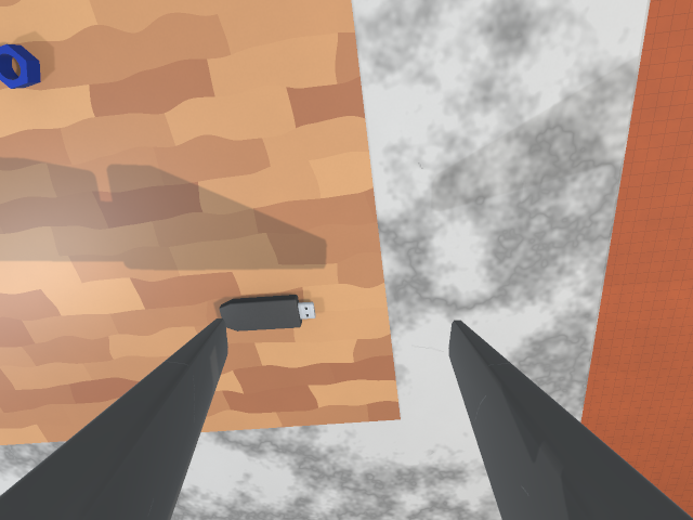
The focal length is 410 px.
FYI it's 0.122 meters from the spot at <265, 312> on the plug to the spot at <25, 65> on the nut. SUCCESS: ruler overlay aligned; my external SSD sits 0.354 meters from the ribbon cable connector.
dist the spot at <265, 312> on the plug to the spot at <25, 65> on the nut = 0.122 meters
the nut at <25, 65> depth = 0.14 meters
